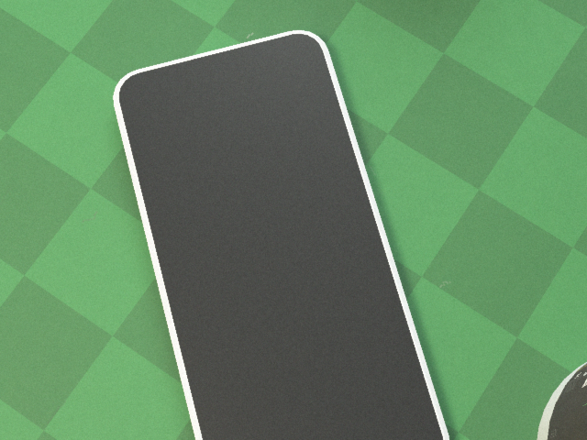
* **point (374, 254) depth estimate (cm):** 32.9
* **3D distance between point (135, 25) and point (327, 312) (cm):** 12
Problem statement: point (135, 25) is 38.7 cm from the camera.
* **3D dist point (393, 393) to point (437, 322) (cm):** 3.1
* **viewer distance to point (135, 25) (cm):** 38.7
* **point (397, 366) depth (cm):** 34.2
